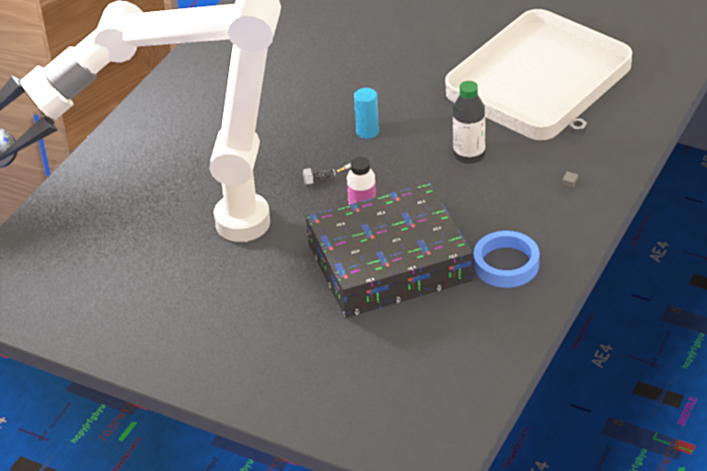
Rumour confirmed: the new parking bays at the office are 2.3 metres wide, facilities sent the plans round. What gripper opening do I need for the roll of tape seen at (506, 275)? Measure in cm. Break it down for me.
Depth ≈ 264.3 cm
Edges: (474, 259), (538, 259)
Span in the image = 538 - 474 = 64 px
Focal length ≈ 1760 px
Actual span = depth × span in the image / focal length = 264.3 × 64 / 1760 = 9.6 cm
